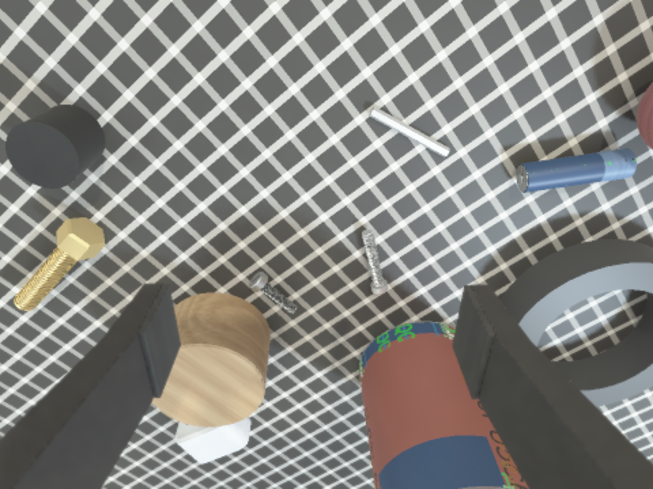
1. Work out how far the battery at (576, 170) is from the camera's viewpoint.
Looks like 8.4 inches.
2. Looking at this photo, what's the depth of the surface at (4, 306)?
That's 10 inches.
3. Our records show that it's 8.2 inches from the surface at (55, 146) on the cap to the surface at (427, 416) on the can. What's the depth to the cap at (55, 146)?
7.3 inches from the camera.
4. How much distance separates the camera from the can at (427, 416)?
The camera is 8.6 inches from the can at (427, 416).
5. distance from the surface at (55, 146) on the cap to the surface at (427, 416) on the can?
I get 8.2 inches.
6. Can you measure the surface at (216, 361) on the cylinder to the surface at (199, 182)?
I get 3.7 inches.
